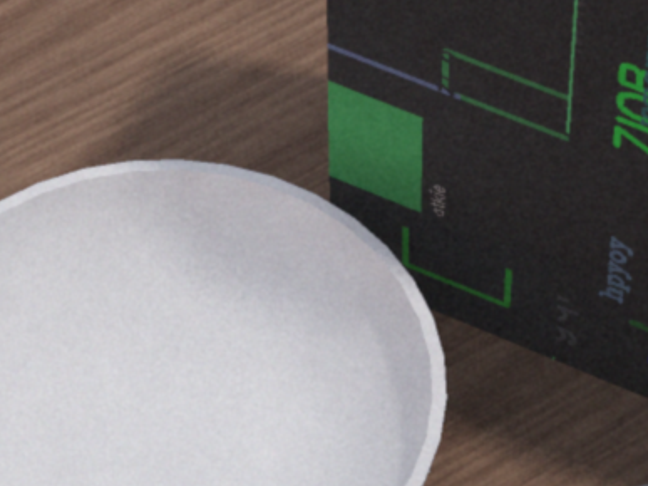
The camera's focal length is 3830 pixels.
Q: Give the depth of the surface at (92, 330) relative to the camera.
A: 91.2 centimeters
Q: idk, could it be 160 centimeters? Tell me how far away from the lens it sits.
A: 91.2 centimeters
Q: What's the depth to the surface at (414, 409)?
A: 87.5 centimeters
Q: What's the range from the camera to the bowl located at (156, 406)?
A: 90.6 centimeters
